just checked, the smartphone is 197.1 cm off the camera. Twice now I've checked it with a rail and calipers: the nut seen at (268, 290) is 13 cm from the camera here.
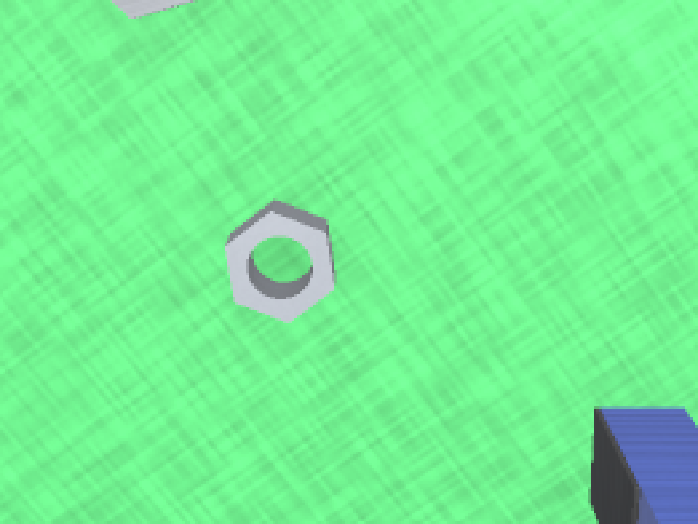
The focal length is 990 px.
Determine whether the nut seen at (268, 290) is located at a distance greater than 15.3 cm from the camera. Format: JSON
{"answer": false}
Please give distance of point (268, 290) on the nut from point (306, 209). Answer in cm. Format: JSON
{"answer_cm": 1.2}
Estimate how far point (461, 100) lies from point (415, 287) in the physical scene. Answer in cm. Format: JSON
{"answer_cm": 2.6}
